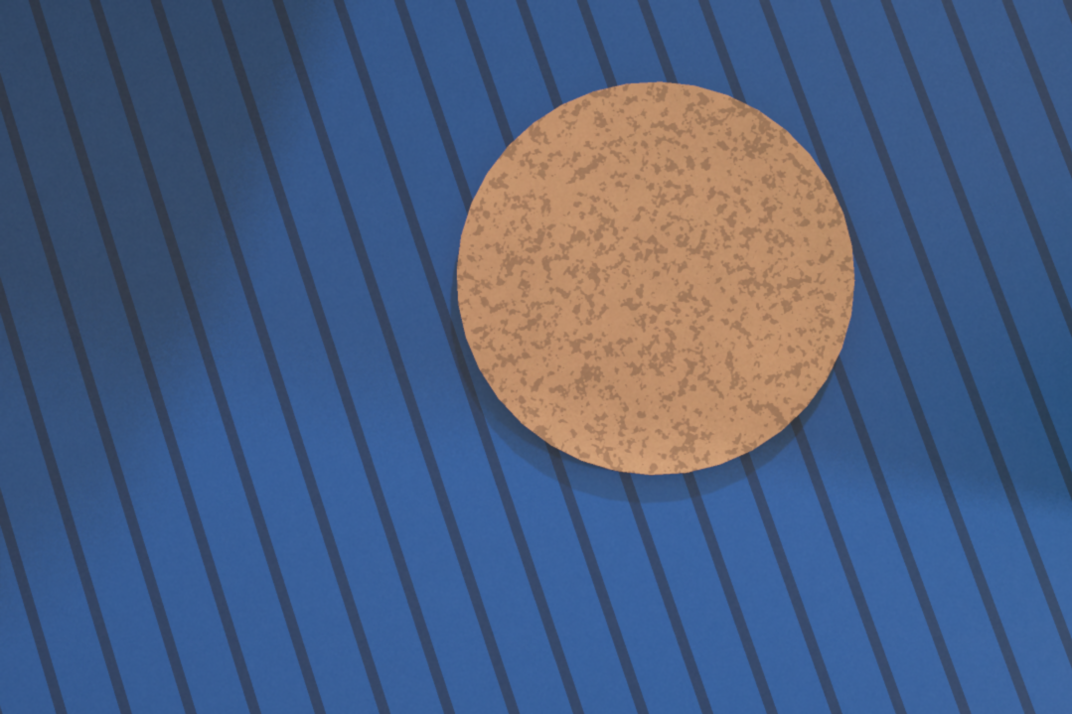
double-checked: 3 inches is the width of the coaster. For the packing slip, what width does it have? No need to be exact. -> The width of the coaster is 3 inches.
